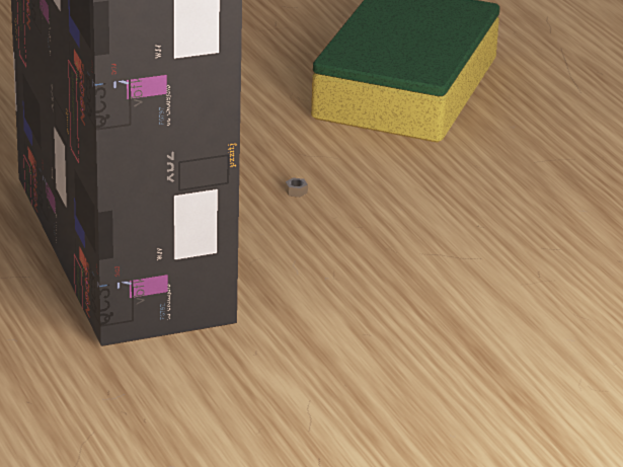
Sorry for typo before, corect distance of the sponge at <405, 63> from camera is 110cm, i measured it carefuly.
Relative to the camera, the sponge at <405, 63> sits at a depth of 110cm.
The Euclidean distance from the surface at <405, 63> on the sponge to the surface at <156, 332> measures 24cm.
